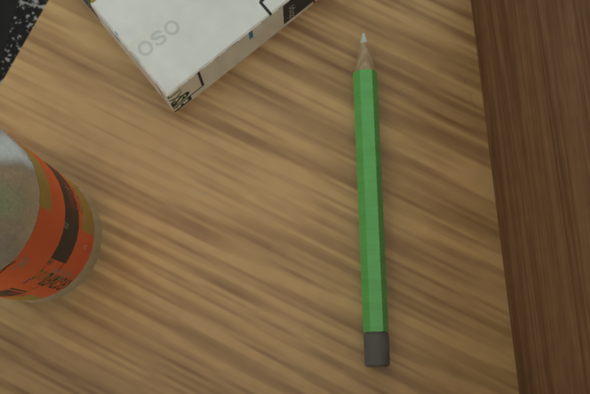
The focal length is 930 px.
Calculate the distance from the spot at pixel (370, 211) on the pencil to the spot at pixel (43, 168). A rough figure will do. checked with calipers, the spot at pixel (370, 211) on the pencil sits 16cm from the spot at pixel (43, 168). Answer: Straight line: 16cm.
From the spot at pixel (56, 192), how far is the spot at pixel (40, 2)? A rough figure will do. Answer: It comes to 116cm.
